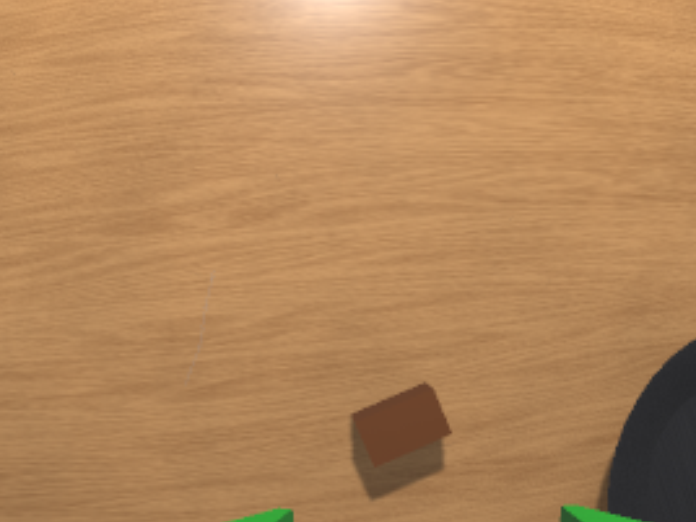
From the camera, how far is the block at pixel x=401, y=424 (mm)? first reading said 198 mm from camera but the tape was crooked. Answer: 252
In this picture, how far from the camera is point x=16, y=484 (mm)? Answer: 254
